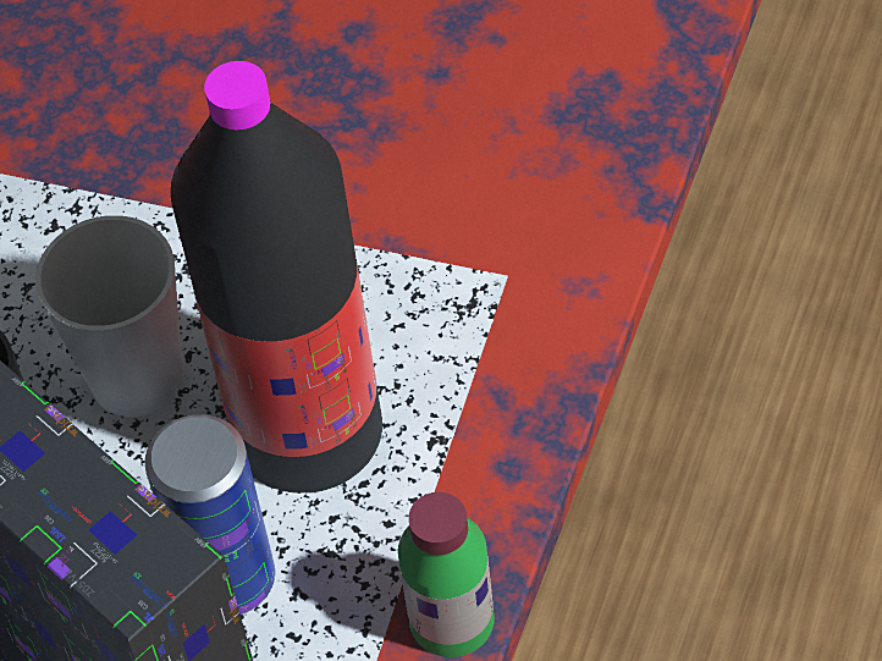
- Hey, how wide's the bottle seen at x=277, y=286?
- 0.09 m
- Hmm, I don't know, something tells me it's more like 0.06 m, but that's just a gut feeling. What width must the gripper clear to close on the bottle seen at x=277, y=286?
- 0.09 m
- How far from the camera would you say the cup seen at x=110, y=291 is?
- 1.48 m
